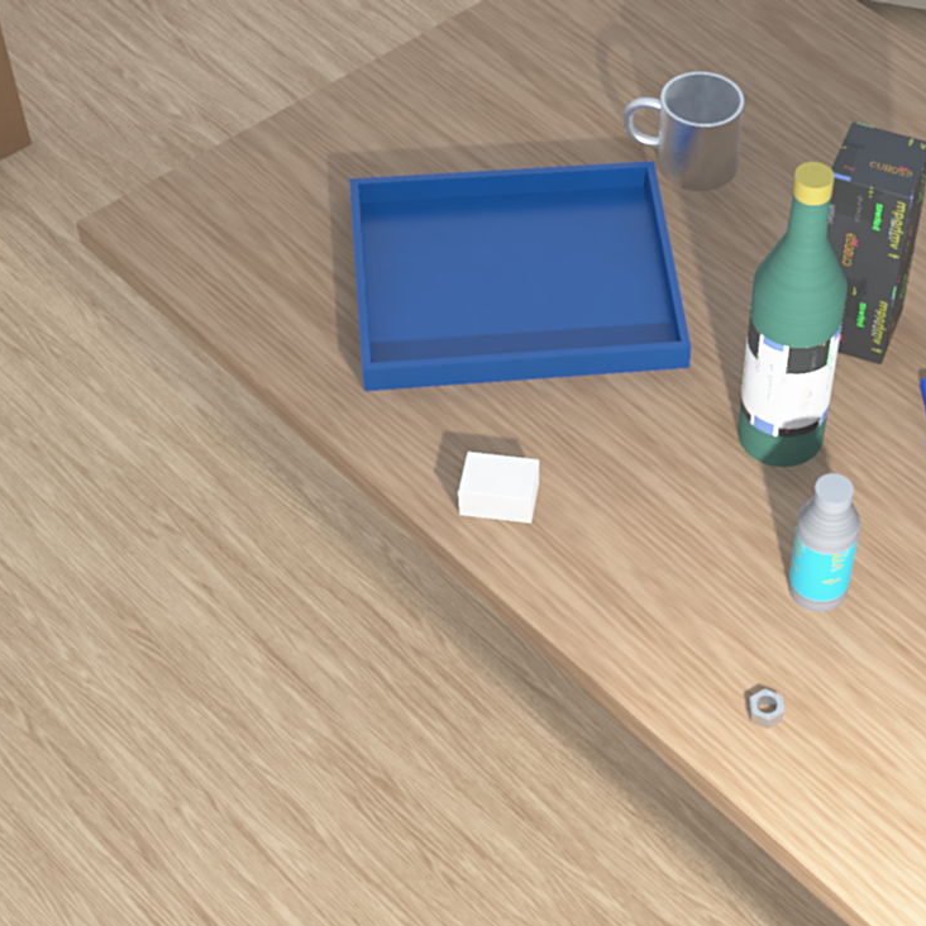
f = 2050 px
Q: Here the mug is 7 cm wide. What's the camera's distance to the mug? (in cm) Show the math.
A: True span: about 7.0 cm, as given
Endpoints: (658, 153), (742, 108)
Span in the image = sqrt((742 - 658)^2 + (153 - 108)^2) = 95 px
Distance from the camera = focal length * true span / span in the image = 2050 * 7.0 / 95 = 151.1 cm
